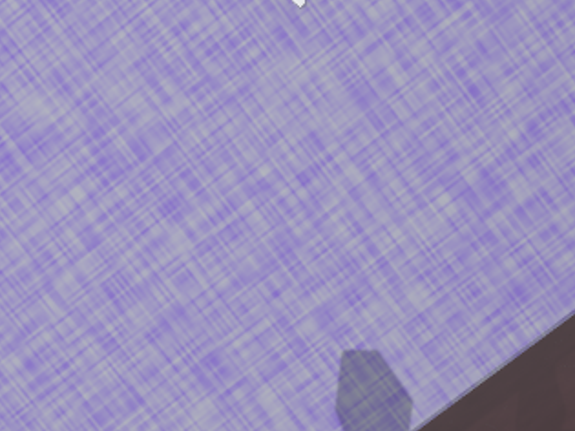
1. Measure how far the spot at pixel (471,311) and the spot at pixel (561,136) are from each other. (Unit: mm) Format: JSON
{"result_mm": 68}
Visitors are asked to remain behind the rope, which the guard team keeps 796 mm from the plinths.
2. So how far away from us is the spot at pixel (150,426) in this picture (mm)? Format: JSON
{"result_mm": 367}
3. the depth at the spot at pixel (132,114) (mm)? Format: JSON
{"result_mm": 362}
